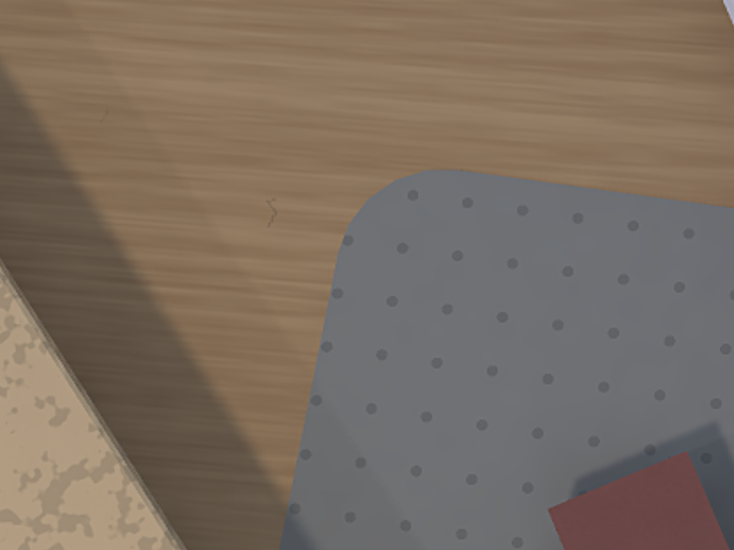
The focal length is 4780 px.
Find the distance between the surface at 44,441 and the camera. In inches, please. 29
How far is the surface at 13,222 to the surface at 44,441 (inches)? 2.6
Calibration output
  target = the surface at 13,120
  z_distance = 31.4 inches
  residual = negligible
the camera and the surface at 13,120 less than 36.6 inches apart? Yes.
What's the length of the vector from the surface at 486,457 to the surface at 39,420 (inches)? 3
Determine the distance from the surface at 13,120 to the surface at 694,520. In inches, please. 5.4
